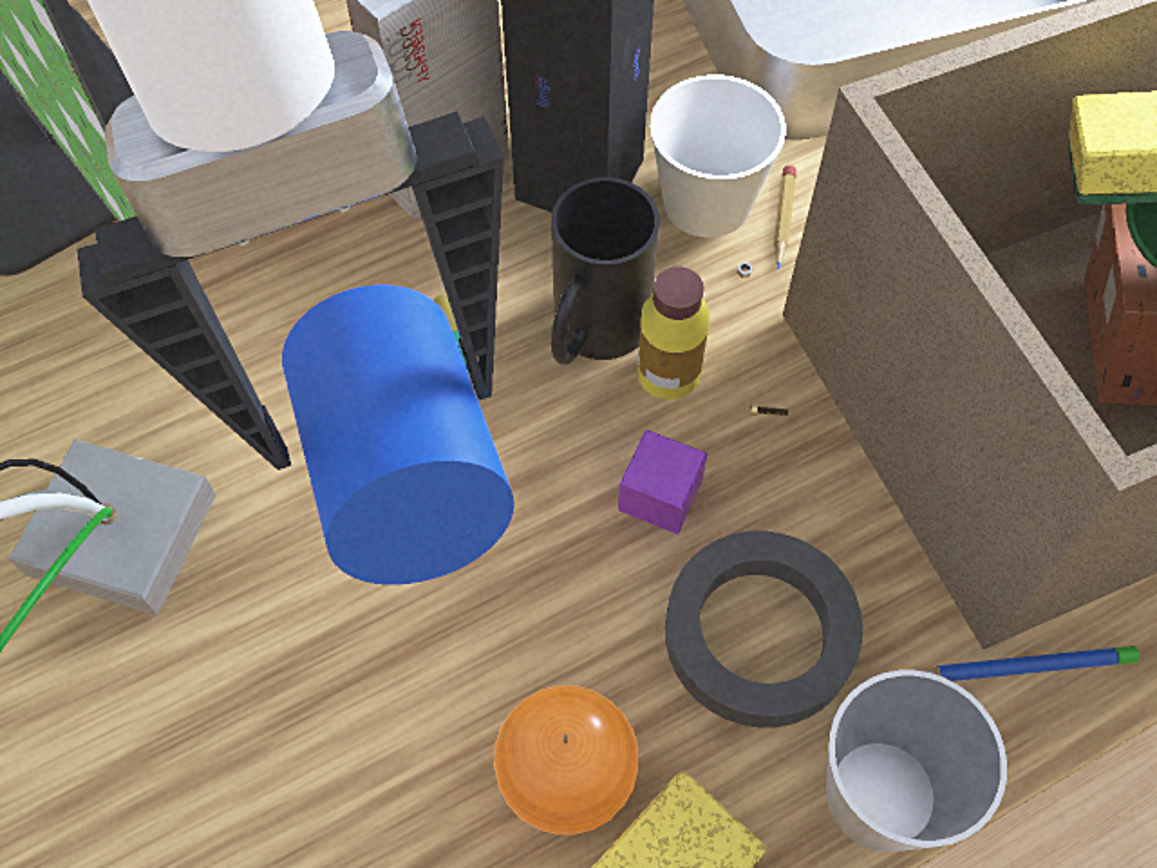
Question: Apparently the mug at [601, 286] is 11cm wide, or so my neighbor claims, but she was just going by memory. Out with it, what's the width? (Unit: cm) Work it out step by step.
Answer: Depth ~ 79.8 cm
Endpoints: (554, 271), (655, 271)
Size in the image = 655 - 554 = 101 px
Focal length ~ 1290 px
True size = depth * size in the image / focal length = 79.8 * 101 / 1290 = 6.2 cm
